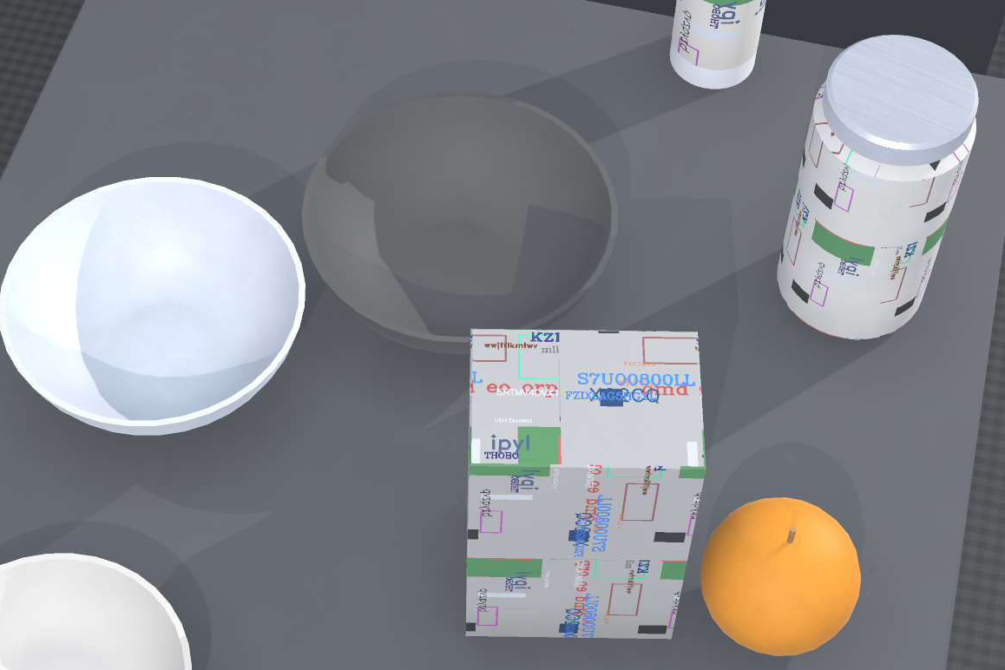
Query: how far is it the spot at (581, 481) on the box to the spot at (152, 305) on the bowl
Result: 0.298 m
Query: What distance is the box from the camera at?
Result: 0.817 m
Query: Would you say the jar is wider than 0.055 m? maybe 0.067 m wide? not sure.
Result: yes
